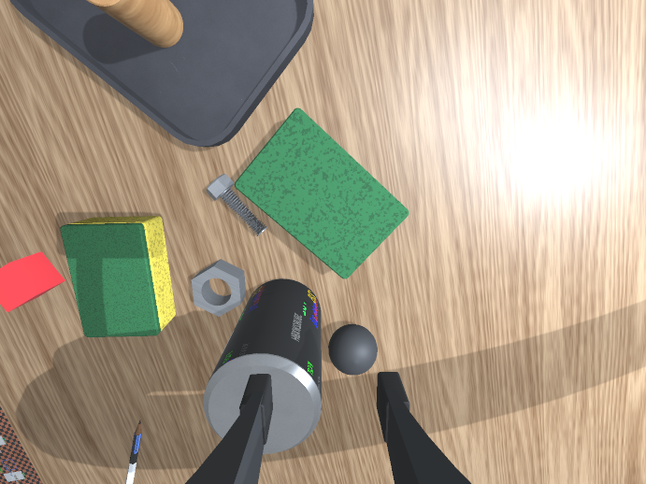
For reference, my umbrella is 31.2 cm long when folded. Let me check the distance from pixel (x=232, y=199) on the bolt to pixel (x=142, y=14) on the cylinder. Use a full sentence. As the crow flies, pixel (x=232, y=199) on the bolt to pixel (x=142, y=14) on the cylinder is 12.4 cm.
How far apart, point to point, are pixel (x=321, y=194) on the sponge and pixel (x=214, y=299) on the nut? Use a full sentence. Measured point to point, pixel (x=321, y=194) on the sponge and pixel (x=214, y=299) on the nut are 13.2 cm apart.
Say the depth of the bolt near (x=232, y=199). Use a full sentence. The distance between the lens and the bolt near (x=232, y=199) is 26.4 cm.
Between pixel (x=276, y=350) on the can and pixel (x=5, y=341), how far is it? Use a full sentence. Taking depth into account, pixel (x=276, y=350) on the can and pixel (x=5, y=341) are 29.4 cm apart.
